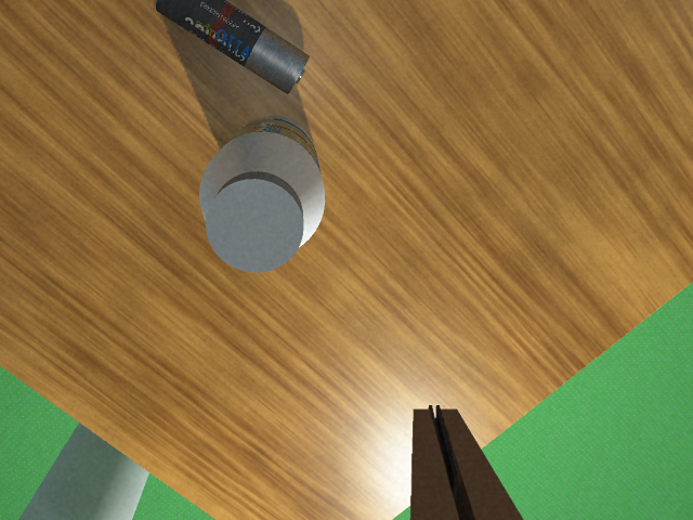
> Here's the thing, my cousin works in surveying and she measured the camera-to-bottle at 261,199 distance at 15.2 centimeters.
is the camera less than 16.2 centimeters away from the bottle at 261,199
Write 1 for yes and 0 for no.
1
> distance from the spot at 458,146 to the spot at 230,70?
11.3 centimeters
